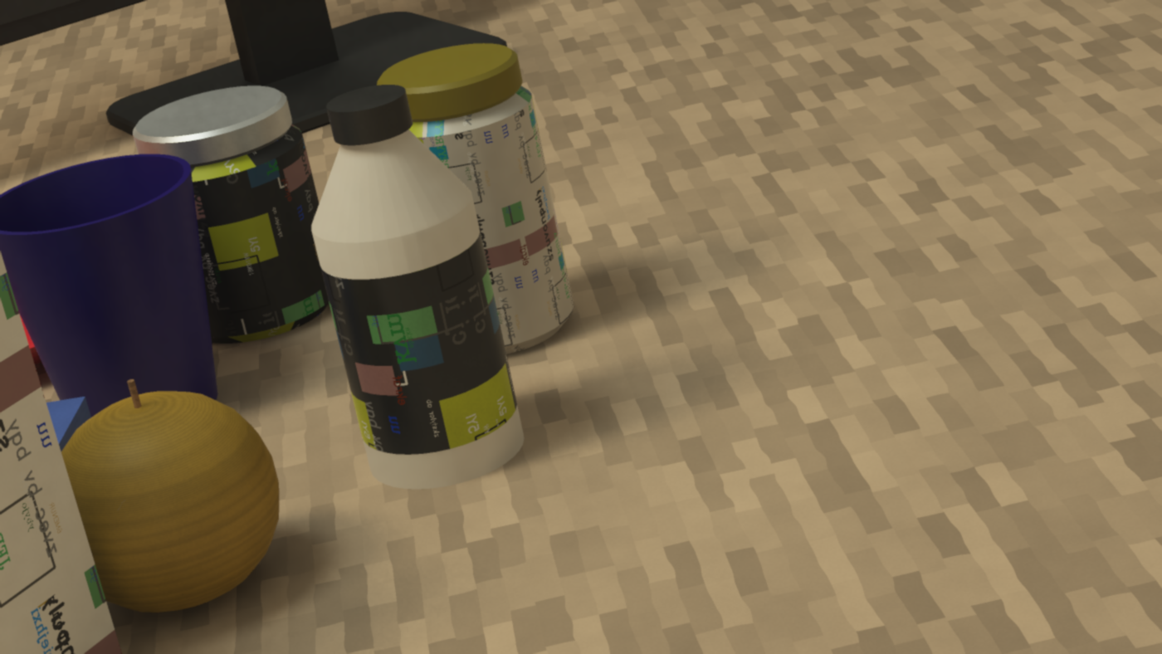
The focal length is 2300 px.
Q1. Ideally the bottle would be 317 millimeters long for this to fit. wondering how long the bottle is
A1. 154 millimeters

